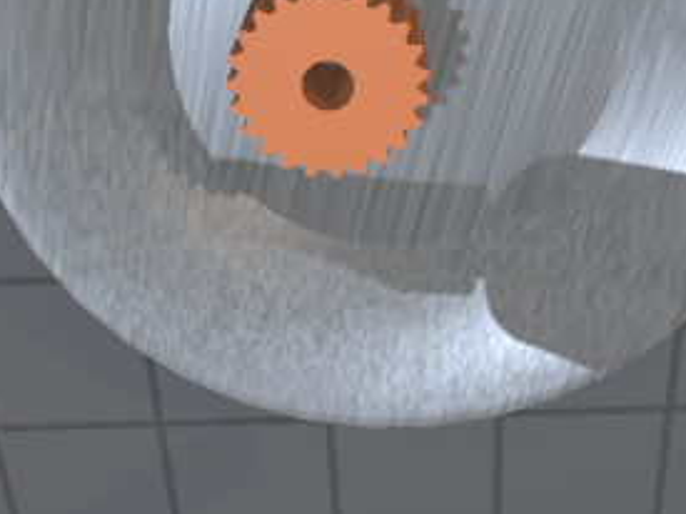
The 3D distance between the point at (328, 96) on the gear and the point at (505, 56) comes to 3 centimetres.
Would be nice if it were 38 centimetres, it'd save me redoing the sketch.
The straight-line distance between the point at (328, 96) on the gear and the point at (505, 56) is 3 centimetres.
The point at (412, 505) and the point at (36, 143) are 12 centimetres apart.
